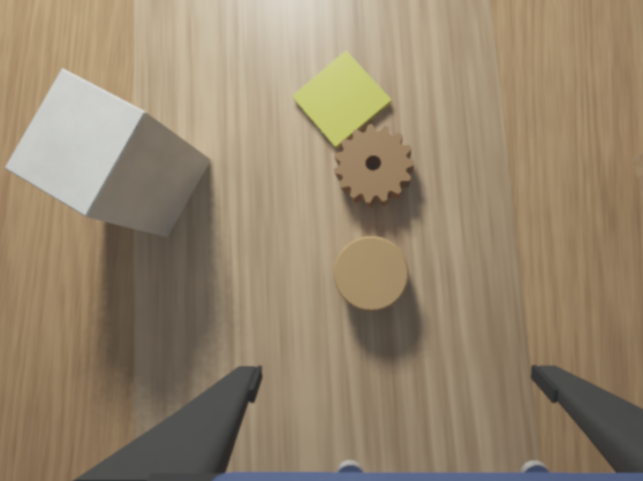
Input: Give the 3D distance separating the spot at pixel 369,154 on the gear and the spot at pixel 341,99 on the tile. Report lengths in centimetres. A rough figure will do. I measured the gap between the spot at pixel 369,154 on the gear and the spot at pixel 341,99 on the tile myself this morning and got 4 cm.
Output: 4 cm
